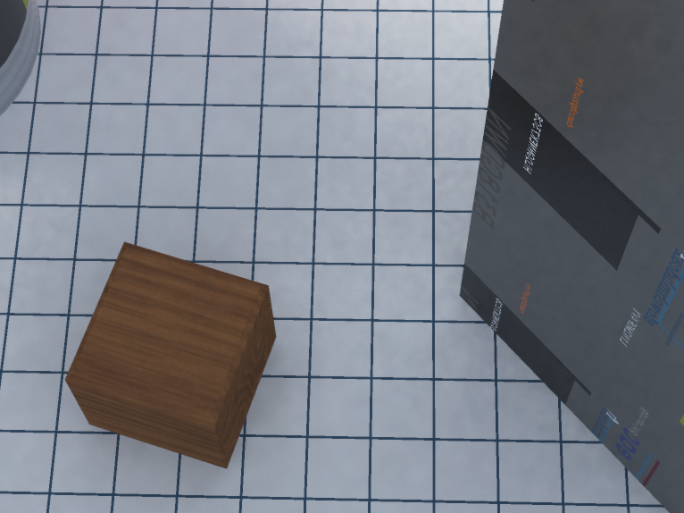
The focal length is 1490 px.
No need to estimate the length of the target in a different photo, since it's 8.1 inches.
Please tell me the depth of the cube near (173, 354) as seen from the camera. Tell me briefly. About 11.6 inches from the camera.
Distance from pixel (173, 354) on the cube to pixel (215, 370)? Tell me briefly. It's about 0.4 inches.
